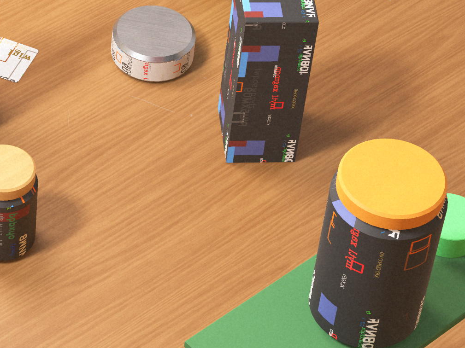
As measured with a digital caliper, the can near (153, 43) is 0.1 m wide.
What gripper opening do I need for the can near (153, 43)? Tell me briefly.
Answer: 0.1 m wide.
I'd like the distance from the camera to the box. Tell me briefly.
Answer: Depth: 2.43 m.
